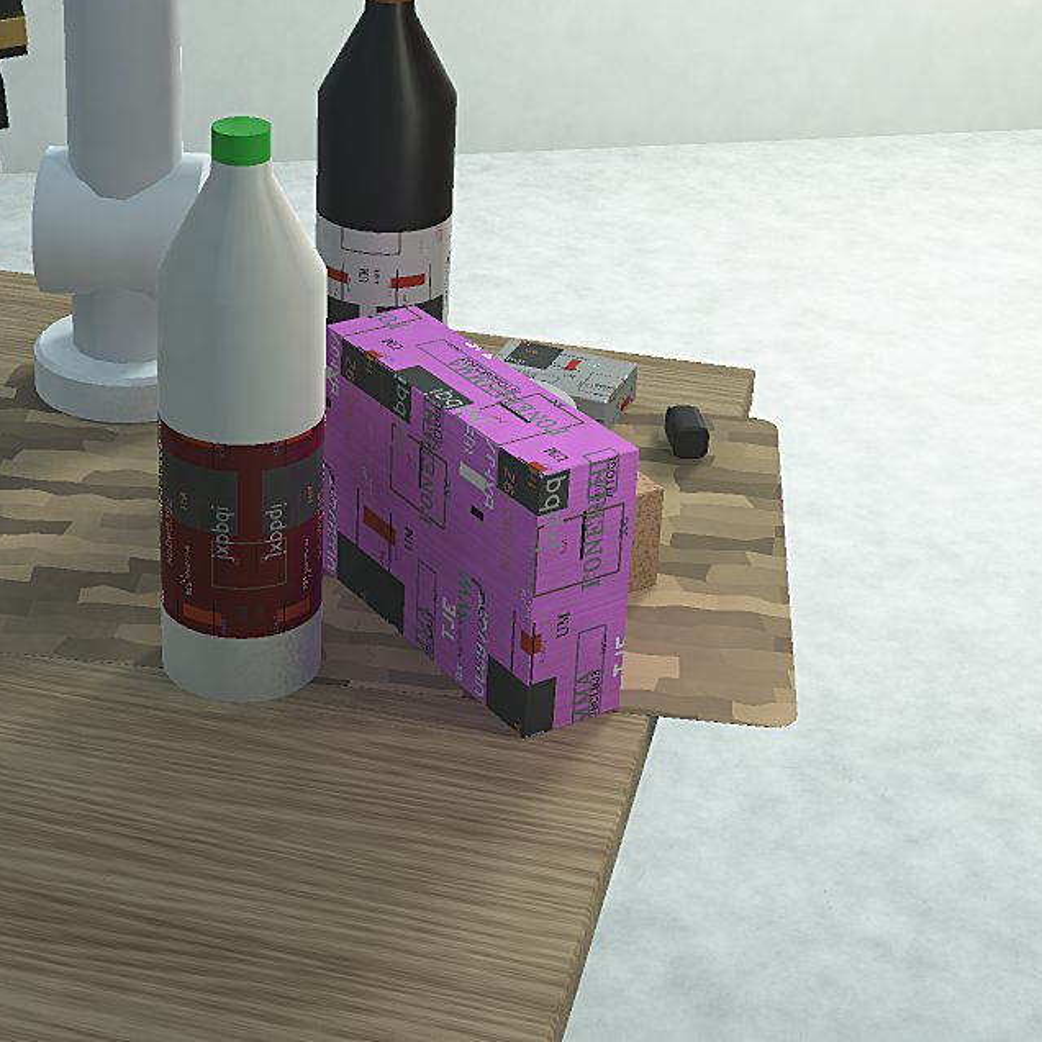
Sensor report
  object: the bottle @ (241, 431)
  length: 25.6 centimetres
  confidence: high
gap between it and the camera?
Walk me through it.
Actual size ≈ 25.6 cm (from the question)
Endpoints: (241, 117), (241, 702)
Size in the image = 702 - 117 = 585 px
Focal length ≈ 2290 px
Distance from the camera = focal length * actual size / size in the image = 2290 * 25.6 / 585 = 100.2 cm
